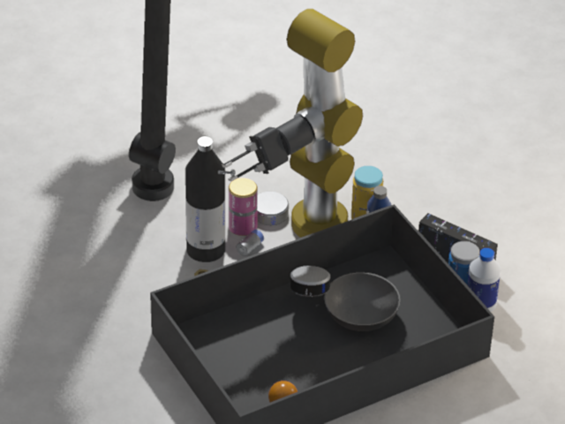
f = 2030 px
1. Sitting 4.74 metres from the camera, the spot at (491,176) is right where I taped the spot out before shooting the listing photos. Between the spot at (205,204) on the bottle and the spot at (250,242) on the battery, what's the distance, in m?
The spot at (205,204) on the bottle and the spot at (250,242) on the battery are 0.17 metres apart.
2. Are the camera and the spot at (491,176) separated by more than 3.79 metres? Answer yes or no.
yes
